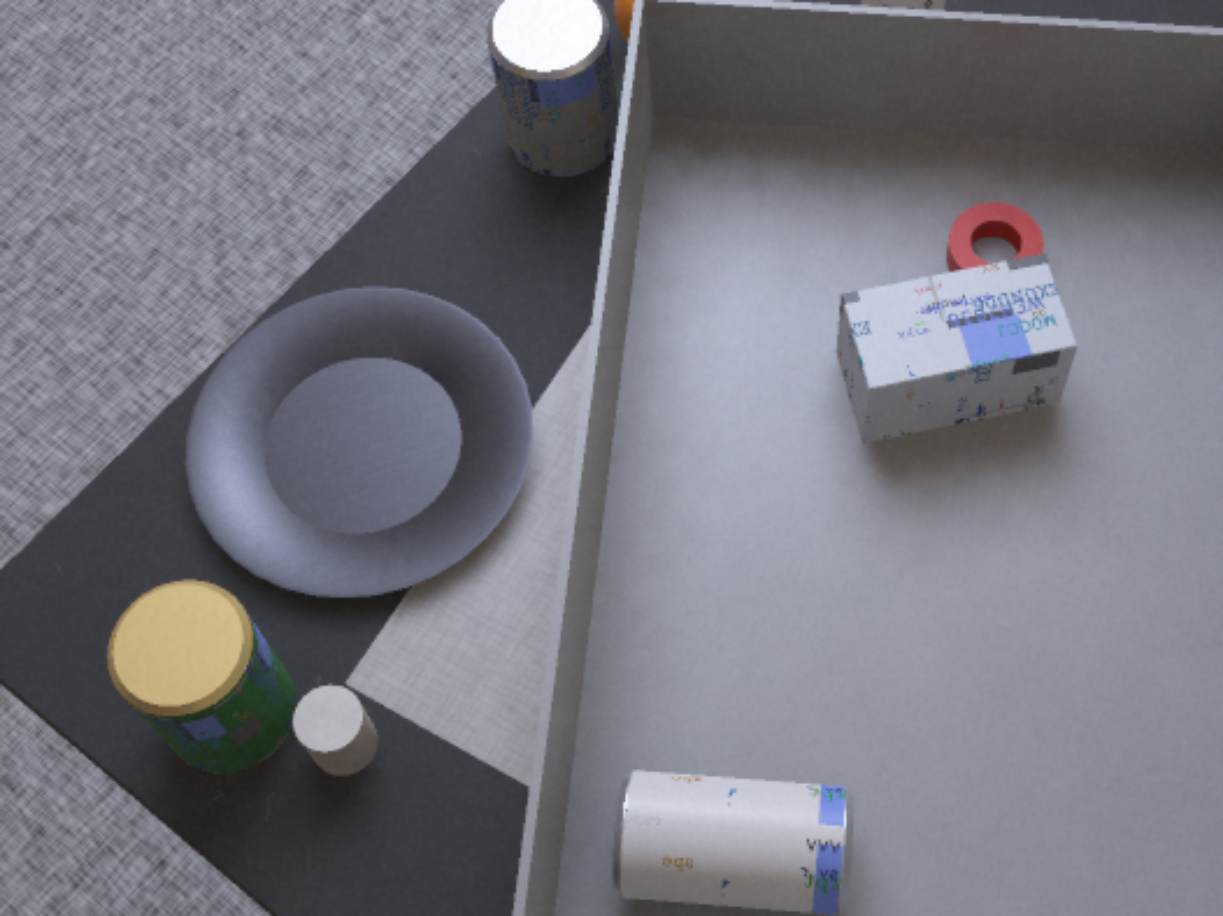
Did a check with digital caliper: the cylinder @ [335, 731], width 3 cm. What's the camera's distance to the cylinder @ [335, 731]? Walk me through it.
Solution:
Real size ~ 3.0 cm (as stated)
Edges: (308, 748), (364, 711)
Size in pixels = sqrt((364 - 308)**2 + (748 - 711)**2) = 67 px
Focal length ~ 1870 px
Distance = focal length * real size / size in pixels = 1870 * 3.0 / 67 = 83.7 cm
